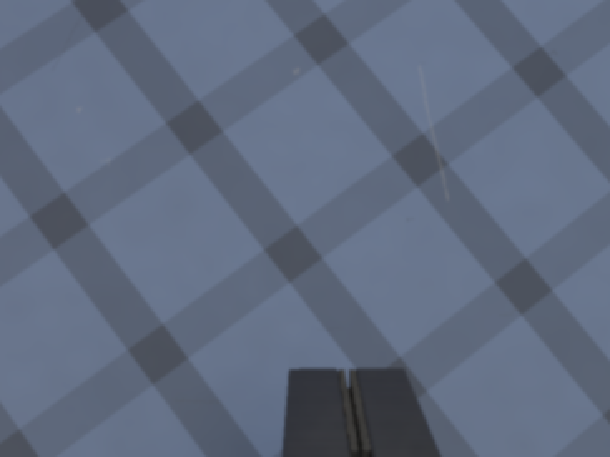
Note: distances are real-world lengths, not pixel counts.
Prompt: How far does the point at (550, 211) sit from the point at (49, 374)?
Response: 0.112m

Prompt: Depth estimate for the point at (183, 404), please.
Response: 0.157m

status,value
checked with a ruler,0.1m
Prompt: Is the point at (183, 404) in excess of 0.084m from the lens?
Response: yes

